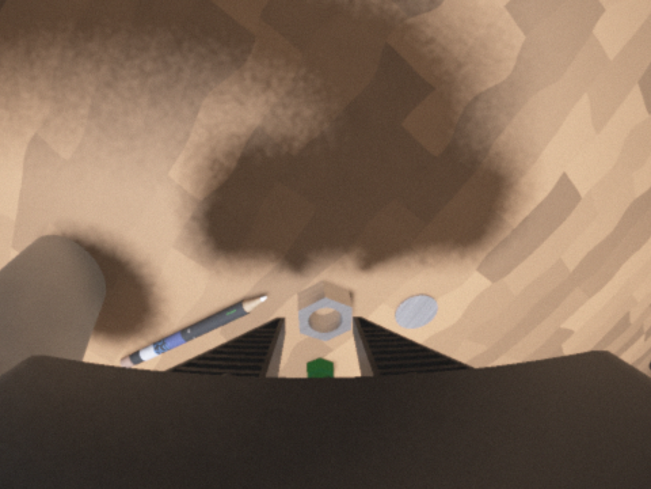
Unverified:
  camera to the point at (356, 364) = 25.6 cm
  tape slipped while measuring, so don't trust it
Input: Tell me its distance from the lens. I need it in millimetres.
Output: 217 mm
